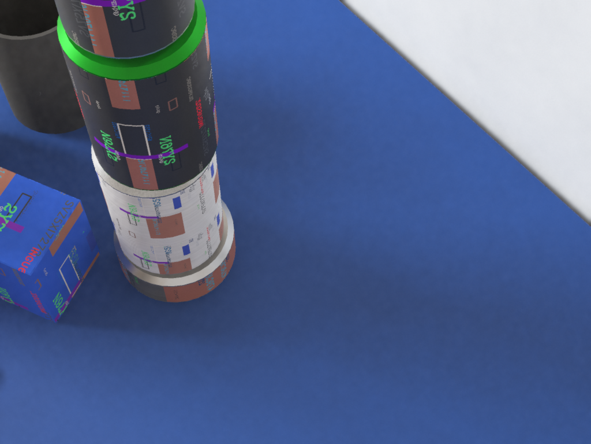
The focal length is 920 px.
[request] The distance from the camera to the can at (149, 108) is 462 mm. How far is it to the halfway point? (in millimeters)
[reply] That comes to 231 mm.
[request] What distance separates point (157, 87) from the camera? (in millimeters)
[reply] 450 mm from the camera.
